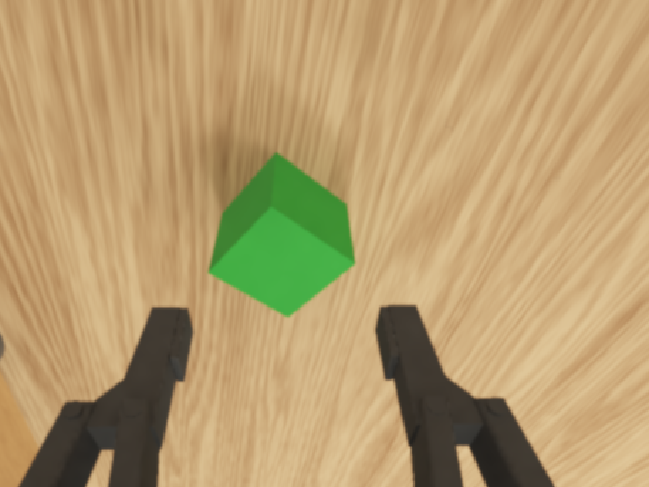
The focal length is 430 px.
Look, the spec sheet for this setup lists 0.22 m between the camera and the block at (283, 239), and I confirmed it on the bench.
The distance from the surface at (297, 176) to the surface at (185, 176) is 0.07 m.
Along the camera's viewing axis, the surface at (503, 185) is 0.28 m out.
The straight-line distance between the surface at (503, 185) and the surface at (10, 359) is 0.43 m.
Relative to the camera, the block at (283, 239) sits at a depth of 0.22 m.
